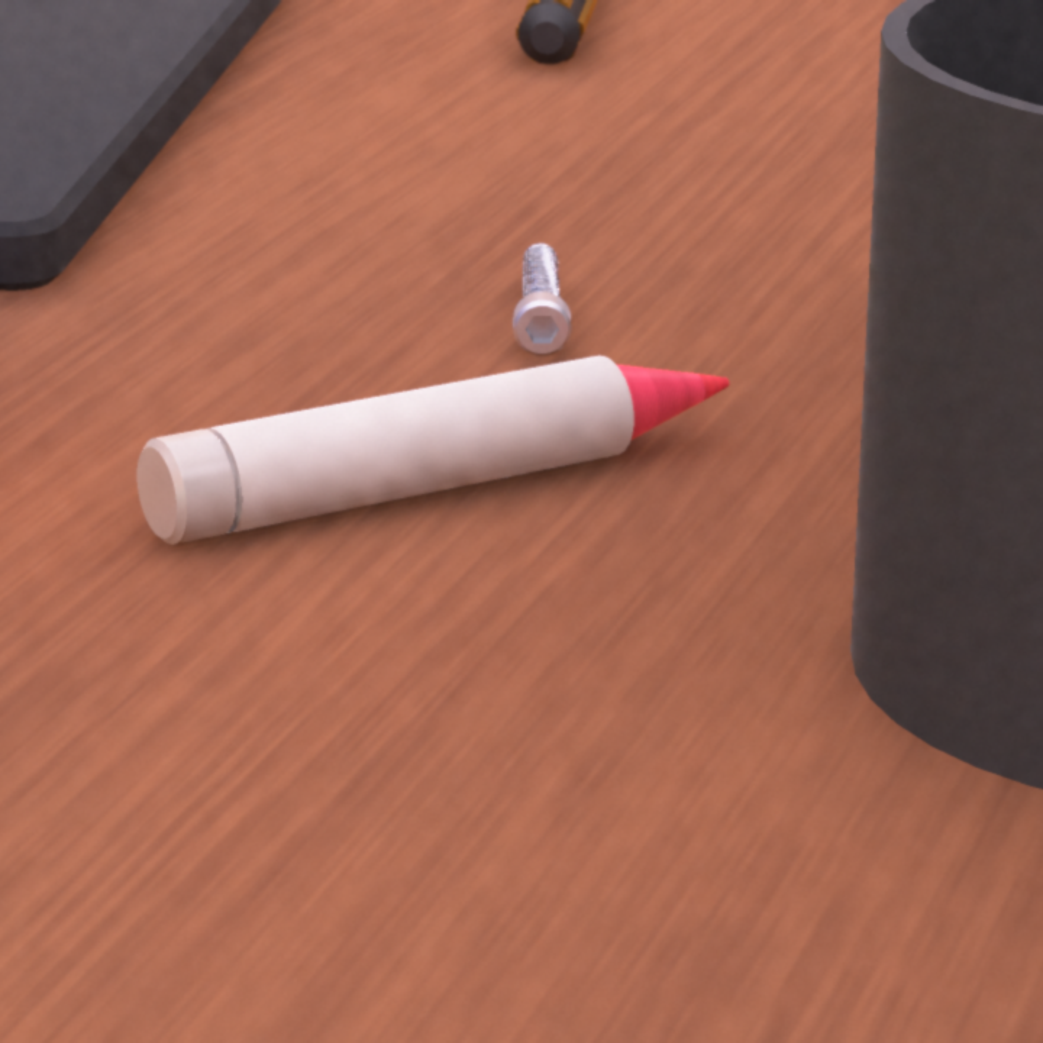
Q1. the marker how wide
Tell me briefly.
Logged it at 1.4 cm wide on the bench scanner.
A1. 1.4 cm wide.

